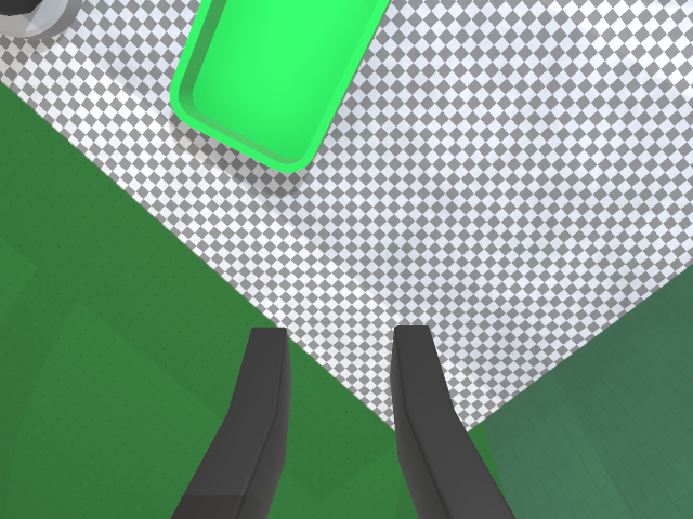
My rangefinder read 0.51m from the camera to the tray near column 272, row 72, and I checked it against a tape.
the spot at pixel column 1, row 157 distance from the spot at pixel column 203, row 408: 1.14m
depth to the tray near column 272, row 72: 0.51m
